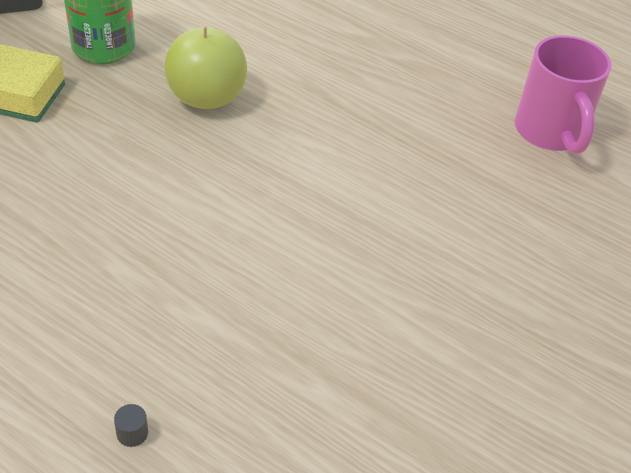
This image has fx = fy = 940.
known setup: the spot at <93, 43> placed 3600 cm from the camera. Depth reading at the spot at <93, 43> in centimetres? Roughly 85.6 cm. The 3600 cm figure must have the wrong number or unit.
